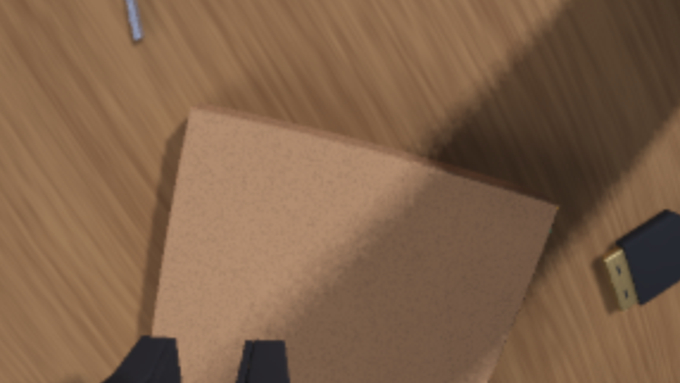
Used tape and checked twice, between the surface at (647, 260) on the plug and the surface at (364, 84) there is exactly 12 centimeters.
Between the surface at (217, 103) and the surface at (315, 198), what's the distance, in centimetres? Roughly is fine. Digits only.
4
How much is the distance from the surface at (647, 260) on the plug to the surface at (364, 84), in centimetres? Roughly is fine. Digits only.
12
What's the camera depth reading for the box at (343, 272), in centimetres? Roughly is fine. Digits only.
16
